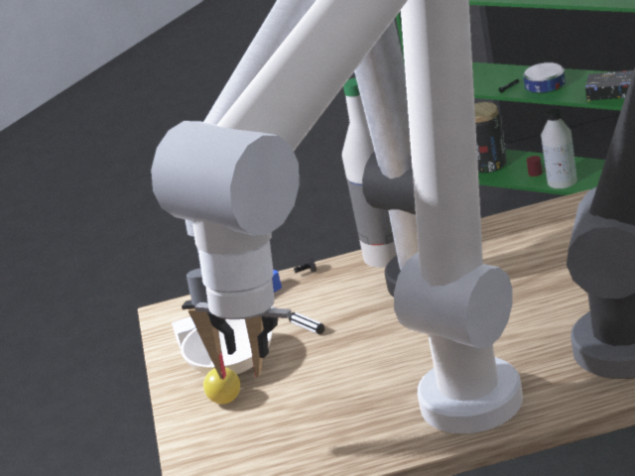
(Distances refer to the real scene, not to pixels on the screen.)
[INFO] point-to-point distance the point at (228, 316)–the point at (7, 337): 2.52 m
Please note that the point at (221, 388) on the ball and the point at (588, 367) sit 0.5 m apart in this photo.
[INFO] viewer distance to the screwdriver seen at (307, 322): 2.19 m
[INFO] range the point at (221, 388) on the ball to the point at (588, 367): 0.5 m
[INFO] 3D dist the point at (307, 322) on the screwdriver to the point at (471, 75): 0.57 m
